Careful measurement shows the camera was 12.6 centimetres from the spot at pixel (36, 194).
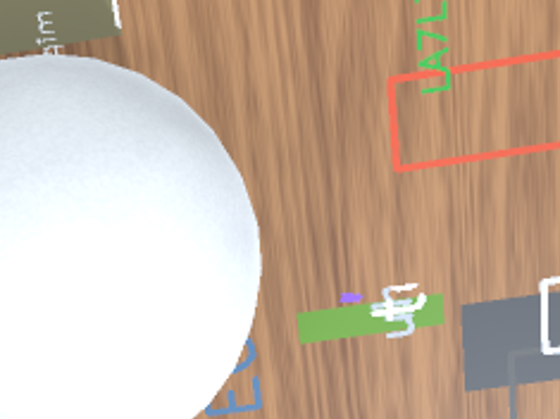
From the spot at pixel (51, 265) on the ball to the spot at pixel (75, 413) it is 2.3 centimetres.
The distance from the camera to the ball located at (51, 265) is 12.5 centimetres.
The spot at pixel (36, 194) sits 12.6 centimetres from the camera.
